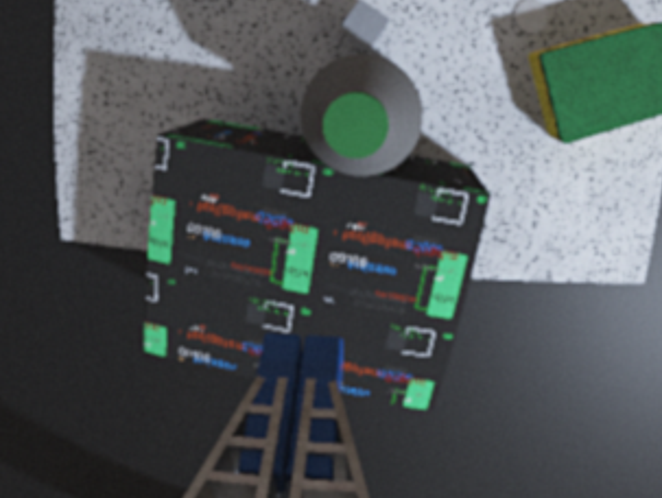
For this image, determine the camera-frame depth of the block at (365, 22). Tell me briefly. Estimated at 35.8 centimeters.
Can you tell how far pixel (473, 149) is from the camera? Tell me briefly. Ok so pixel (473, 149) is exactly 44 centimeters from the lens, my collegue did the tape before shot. According to the information above, 44 centimeters.
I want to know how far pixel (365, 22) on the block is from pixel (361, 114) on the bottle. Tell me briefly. Straight line: 15.8 centimeters.
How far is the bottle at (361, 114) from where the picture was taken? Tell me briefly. 26.9 centimeters from the camera.
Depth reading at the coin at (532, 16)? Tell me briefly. 39.7 centimeters from the camera.
